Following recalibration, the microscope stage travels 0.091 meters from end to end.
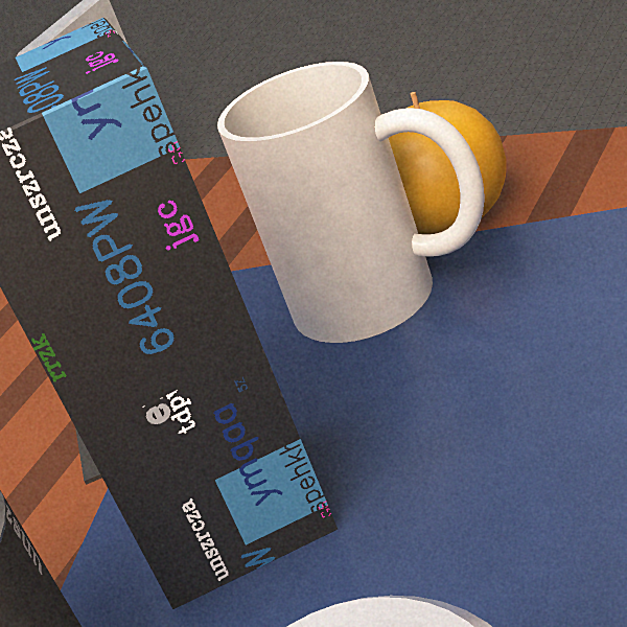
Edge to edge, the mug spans 0.098 meters.
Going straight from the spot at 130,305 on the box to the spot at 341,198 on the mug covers 0.153 meters.
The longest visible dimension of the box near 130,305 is 0.2 meters.
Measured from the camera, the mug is 0.507 meters away.
